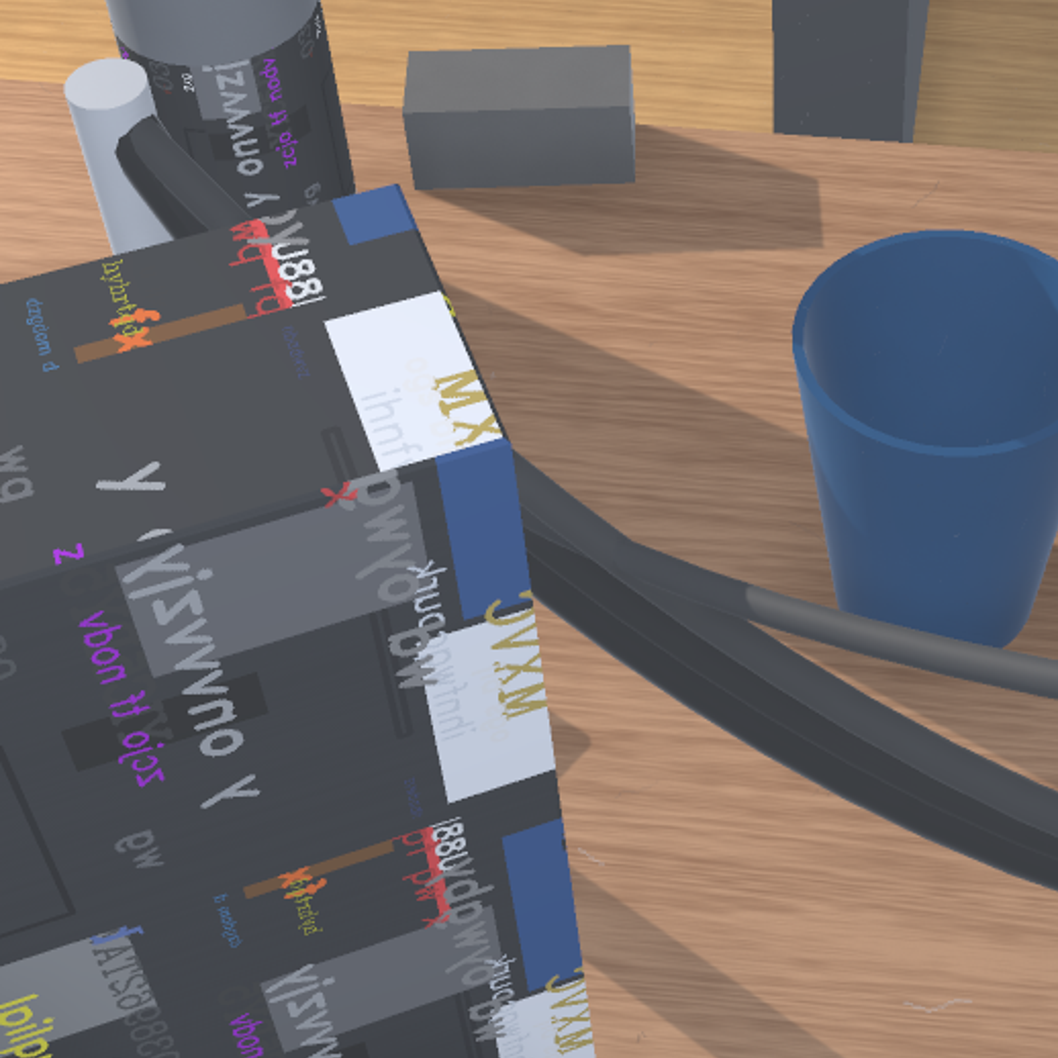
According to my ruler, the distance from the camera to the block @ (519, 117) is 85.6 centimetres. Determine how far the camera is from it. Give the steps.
Depth ≈ 85.6 cm (as stated)
Answer: 85.6 cm
